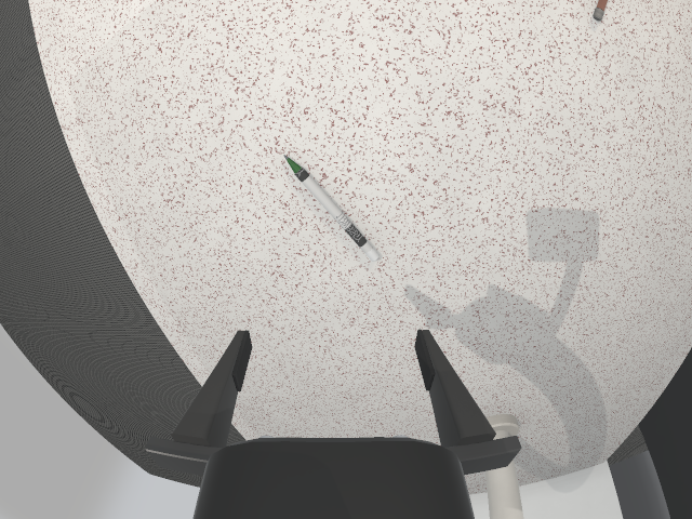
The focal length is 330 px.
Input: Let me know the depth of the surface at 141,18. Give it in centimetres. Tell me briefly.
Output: Its depth is about 19.9 cm.
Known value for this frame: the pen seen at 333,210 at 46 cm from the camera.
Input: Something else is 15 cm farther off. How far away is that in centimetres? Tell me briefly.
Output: It works out to 61 cm.
